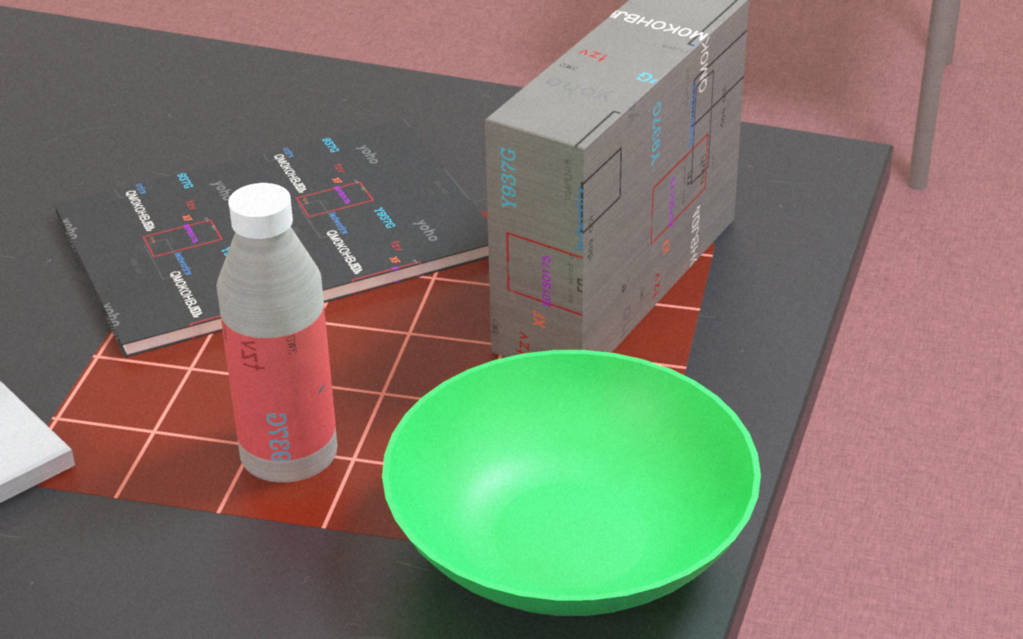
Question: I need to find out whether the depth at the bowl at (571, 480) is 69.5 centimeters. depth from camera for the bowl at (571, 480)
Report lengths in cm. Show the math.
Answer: Physical size ≈ 18.4 cm
Edge pixels: (384, 482), (759, 482)
Apparent size = 759 - 384 = 375 px
Focal length ≈ 1830 px
Depth = focal length · physical size / apparent size = 1830 · 18.4 / 375 = 89.8 cm
